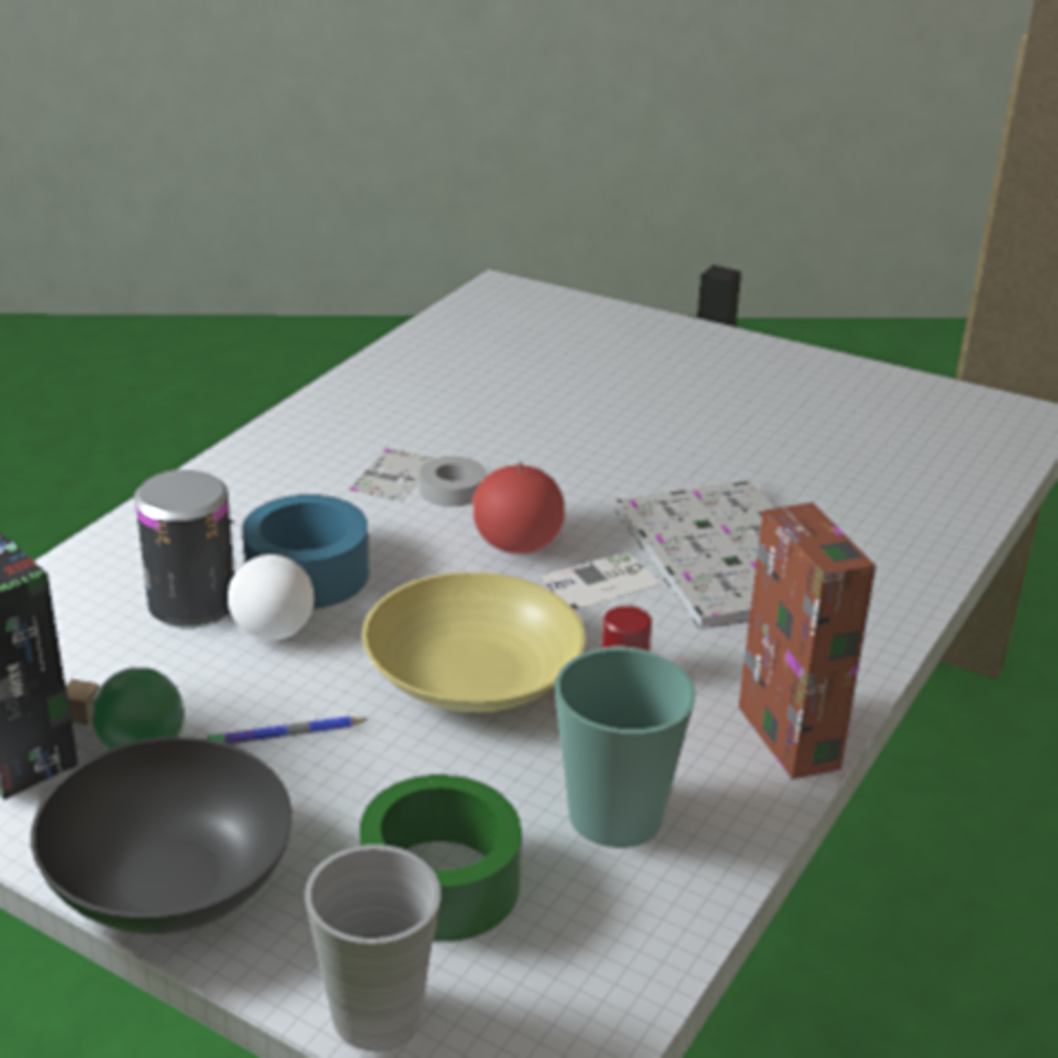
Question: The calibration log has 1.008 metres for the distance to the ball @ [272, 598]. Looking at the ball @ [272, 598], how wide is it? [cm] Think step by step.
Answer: Distance = 100.8 cm (given)
Edge pixels: (230, 597), (311, 597)
Span in pixels = 311 − 230 = 81 px
Focal length ≈ 1590 px
Physical span = distance × span in pixels / focal length = 100.8 × 81 / 1590 = 5.1 cm
